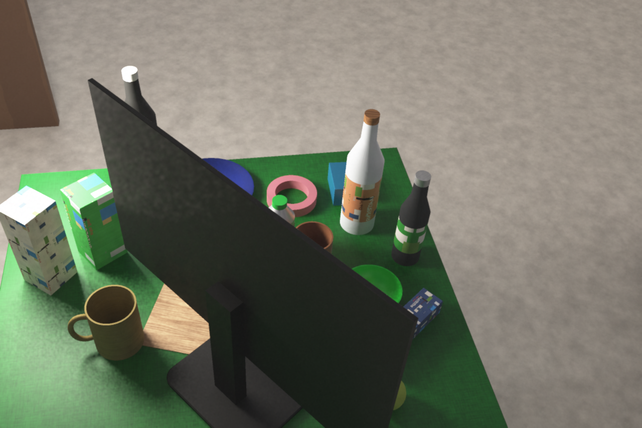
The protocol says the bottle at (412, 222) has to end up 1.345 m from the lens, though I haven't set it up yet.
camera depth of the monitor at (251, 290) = 0.943 m
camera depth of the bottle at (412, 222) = 1.325 m
